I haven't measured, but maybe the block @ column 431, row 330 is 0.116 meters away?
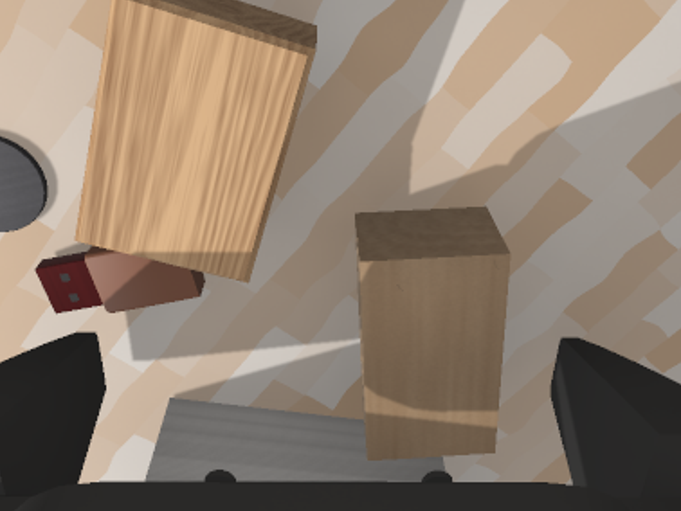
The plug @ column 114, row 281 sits 0.149 meters from the camera.
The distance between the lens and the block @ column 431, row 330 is 0.14 meters.
